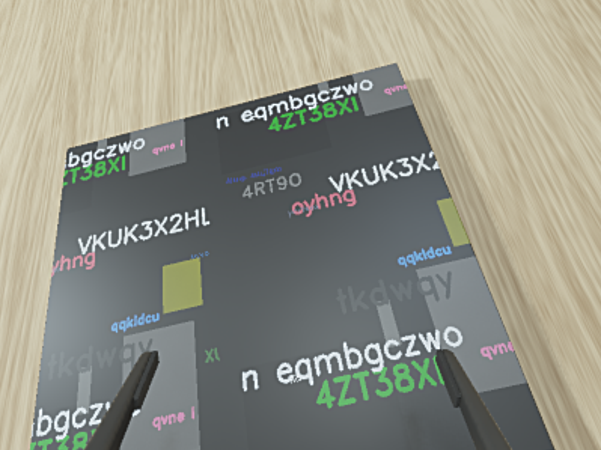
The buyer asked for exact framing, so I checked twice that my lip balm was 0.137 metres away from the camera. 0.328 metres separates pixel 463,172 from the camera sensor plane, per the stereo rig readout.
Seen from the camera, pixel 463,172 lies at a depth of 0.328 metres.
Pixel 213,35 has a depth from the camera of 0.435 metres.
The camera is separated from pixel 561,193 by 0.309 metres.
